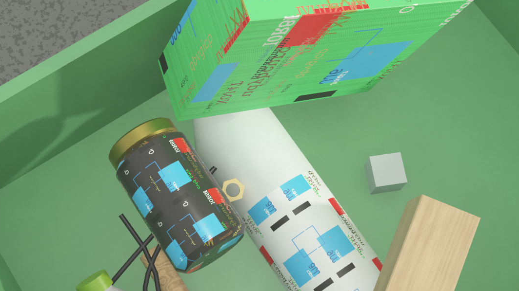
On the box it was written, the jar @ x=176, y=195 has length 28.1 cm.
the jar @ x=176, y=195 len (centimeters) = 28.1
